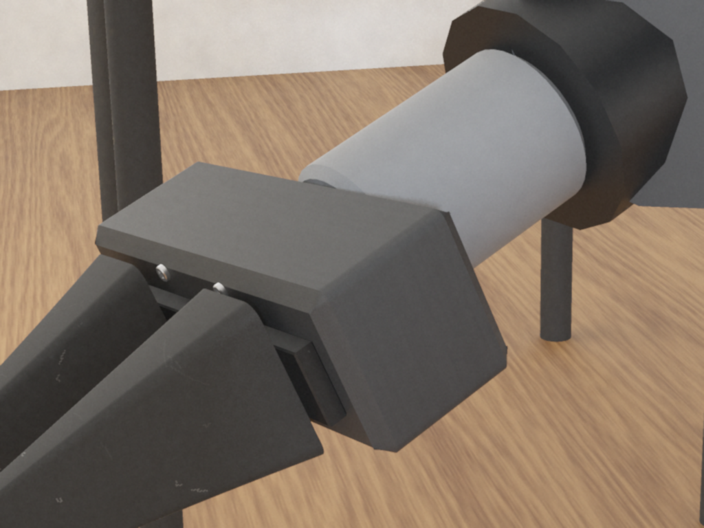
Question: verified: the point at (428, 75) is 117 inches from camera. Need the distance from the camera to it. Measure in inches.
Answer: 117 inches

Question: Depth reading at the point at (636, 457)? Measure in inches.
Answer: 55.8 inches

